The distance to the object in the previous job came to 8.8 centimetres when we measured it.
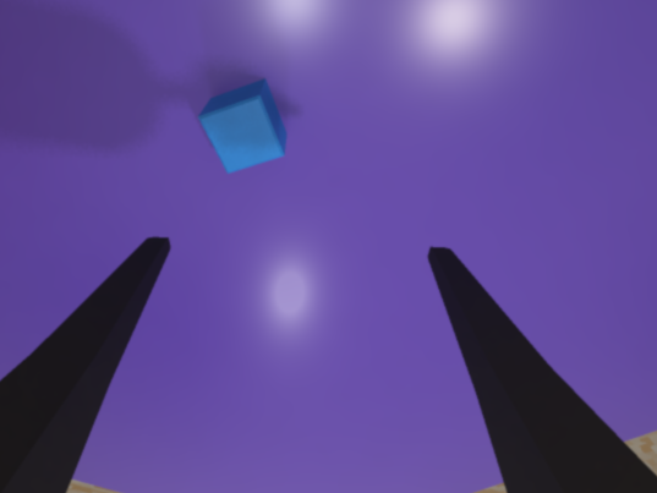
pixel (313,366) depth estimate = 37.9 centimetres.
